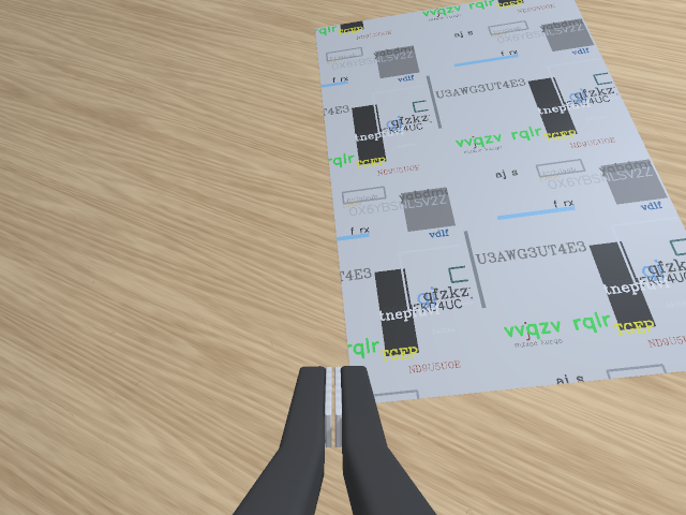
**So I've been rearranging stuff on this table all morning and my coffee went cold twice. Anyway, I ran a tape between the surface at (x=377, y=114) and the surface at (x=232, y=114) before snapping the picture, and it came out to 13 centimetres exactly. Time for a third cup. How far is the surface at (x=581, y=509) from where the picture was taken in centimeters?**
19

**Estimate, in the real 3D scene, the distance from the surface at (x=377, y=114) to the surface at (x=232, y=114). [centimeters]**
13

